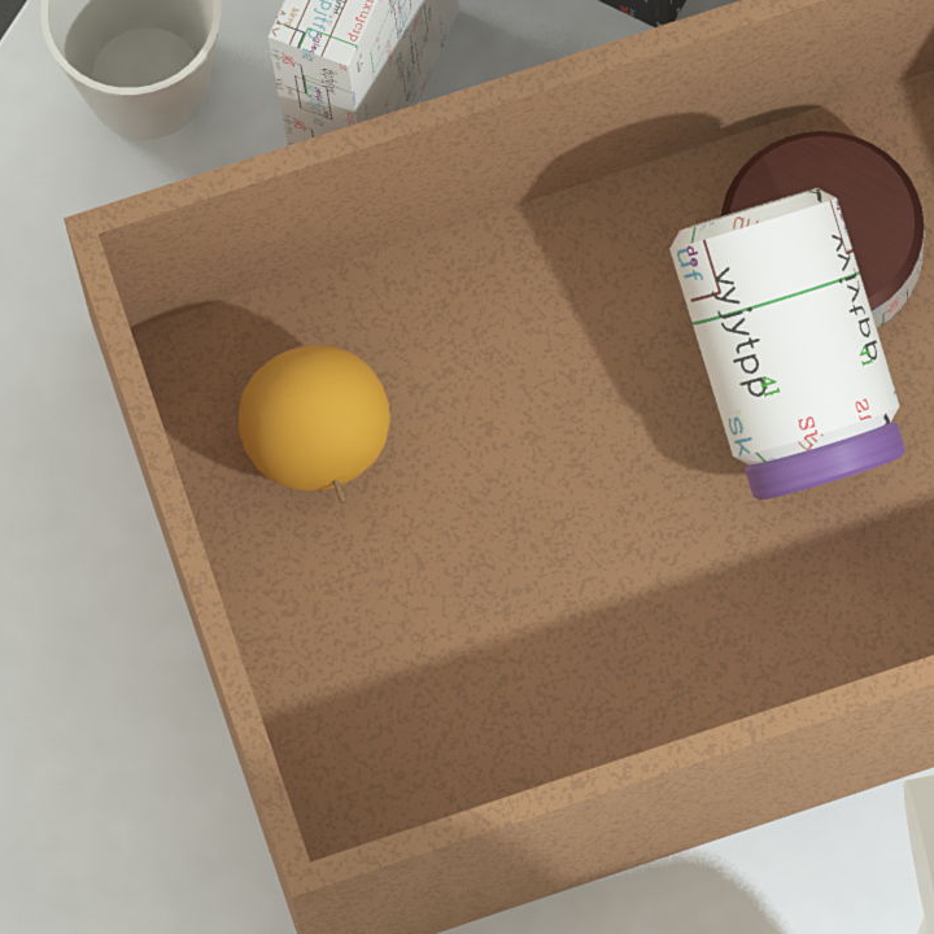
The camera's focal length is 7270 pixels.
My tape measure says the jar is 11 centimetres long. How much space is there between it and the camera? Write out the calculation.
Physical size = 11.0 cm (from the question)
Edge pixels: (749, 209), (831, 480)
Size in the image = √((831 − 749)² + (480 − 209)²) = 283 px
Distance = focal length × physical size ÷ size in the image = 7270 × 11.0 ÷ 283 = 282.6 cm
